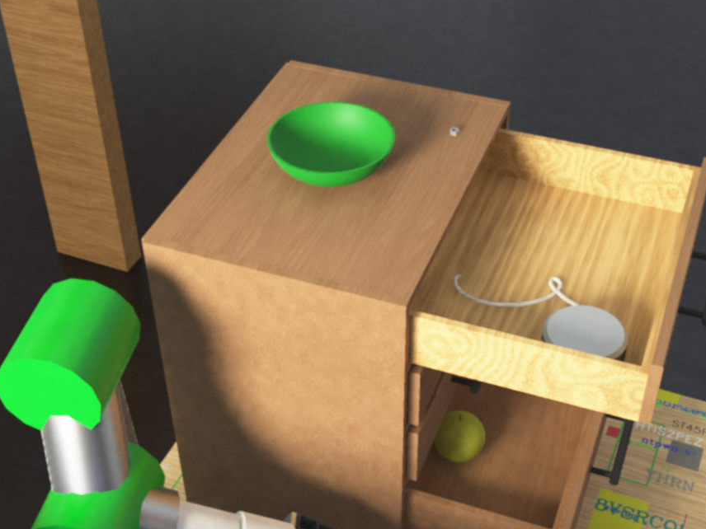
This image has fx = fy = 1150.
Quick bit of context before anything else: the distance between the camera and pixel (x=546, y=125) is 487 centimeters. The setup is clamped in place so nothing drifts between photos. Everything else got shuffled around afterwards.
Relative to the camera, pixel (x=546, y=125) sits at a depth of 487 centimeters.
